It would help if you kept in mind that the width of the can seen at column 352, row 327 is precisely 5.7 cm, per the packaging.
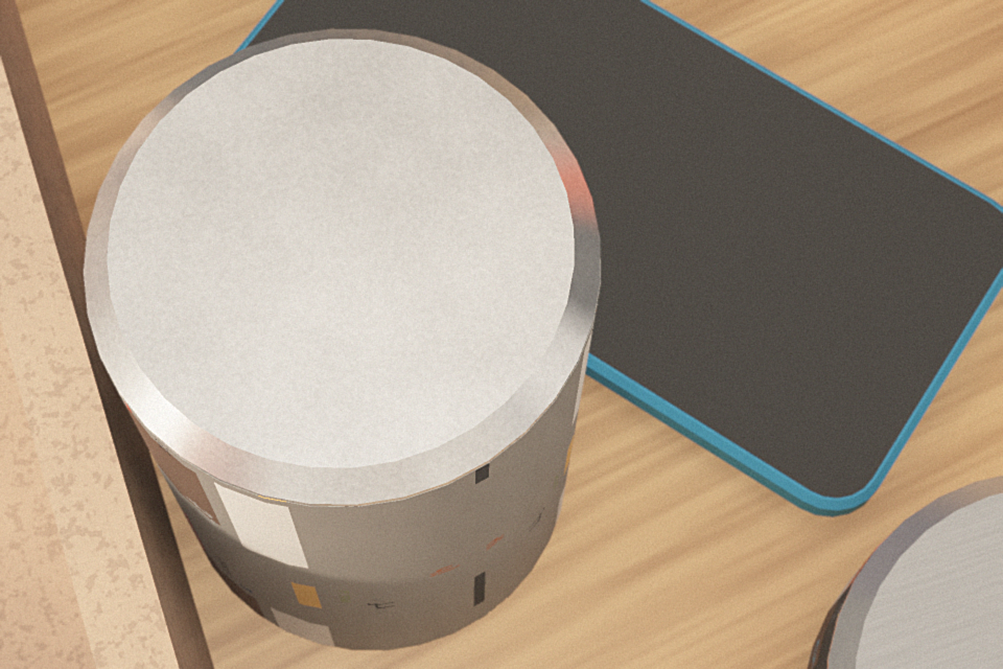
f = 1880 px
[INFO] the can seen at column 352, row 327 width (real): 5.7 cm
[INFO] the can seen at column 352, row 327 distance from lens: 20.6 cm
